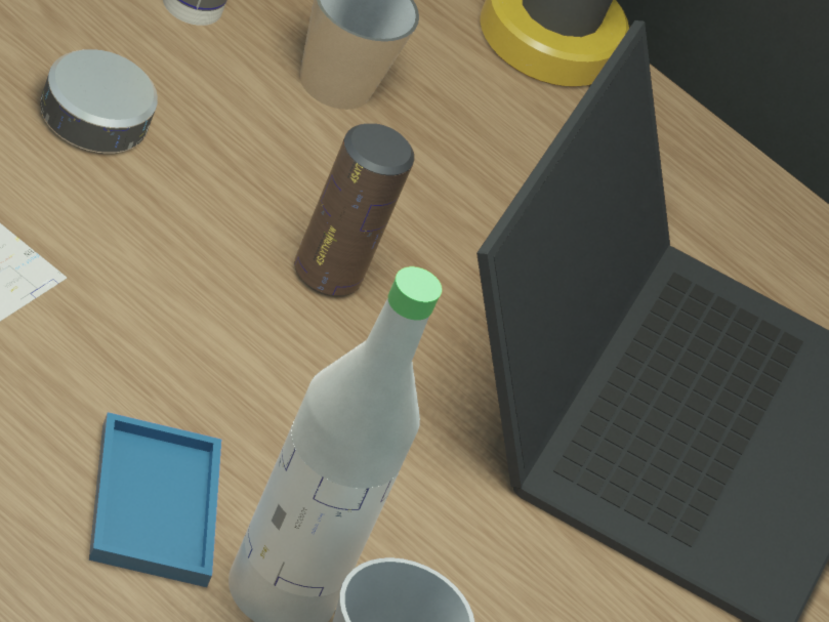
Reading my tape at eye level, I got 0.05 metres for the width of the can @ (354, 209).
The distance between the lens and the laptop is 2.7 metres.
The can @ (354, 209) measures 0.05 metres across.
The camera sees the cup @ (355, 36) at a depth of 2.77 metres.
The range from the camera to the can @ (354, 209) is 2.62 metres.
